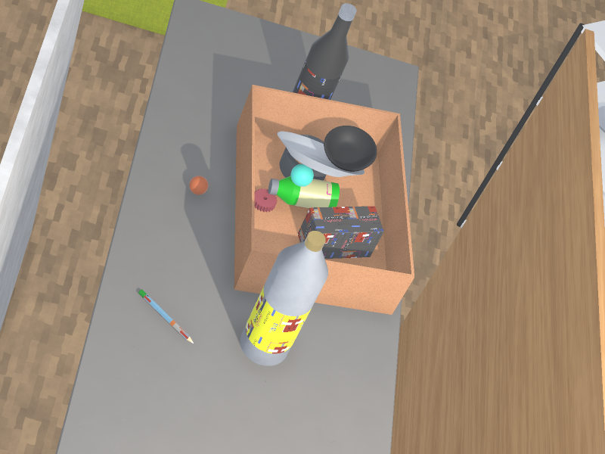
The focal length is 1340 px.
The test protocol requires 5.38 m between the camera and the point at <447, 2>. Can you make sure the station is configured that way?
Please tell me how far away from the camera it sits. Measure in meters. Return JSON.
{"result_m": 4.61}

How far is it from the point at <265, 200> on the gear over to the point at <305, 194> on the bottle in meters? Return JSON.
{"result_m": 0.08}

